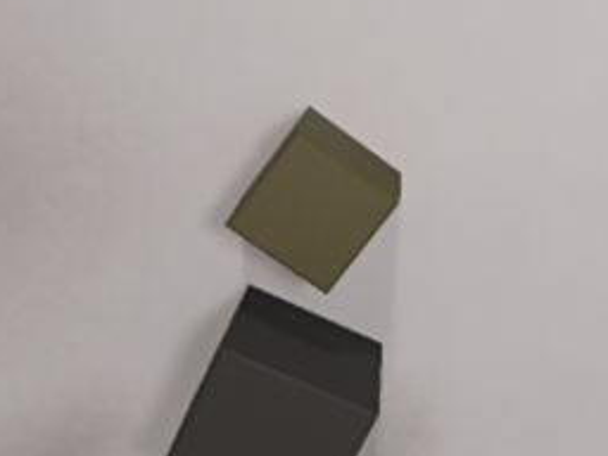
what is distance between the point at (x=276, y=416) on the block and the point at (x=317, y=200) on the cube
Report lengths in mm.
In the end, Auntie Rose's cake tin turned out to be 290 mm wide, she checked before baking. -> 49
